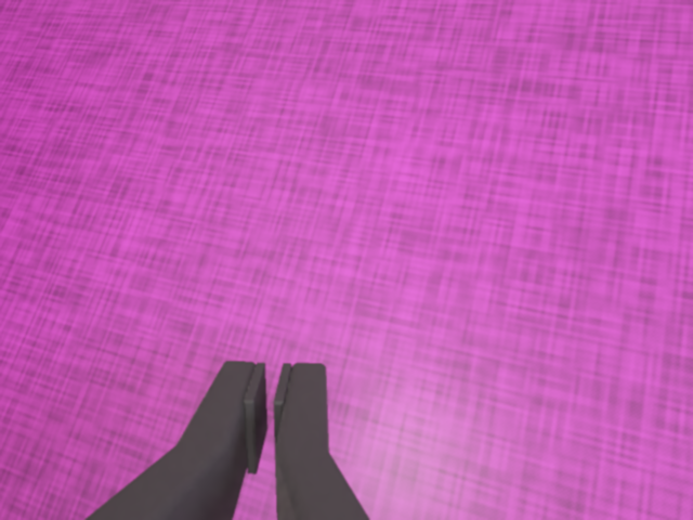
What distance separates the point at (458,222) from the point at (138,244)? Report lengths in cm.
10.8 centimetres
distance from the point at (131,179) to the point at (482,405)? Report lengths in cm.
14.1 centimetres
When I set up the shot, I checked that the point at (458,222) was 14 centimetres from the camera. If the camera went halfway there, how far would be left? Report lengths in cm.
7 centimetres
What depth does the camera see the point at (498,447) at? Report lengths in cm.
12 centimetres
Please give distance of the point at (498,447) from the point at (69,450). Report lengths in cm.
12.4 centimetres
